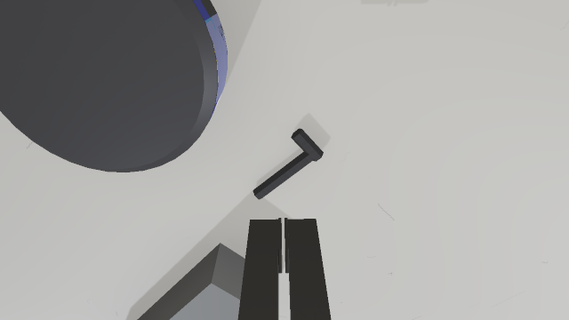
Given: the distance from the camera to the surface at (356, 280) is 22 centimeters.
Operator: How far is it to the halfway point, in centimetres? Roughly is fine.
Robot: 11
